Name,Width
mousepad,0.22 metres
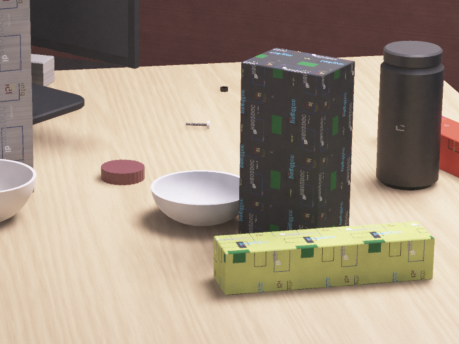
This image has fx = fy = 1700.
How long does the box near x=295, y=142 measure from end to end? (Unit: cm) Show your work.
Distance: about 161.5 cm
Opposite edges: (294, 229), (298, 52)
Size in the image = sqrt((298 - 294)^2 + (229 - 52)^2) = 177 px
Real size = distance * size in the image / focal length = 161.5 * 177 / 1700 = 16.8 cm
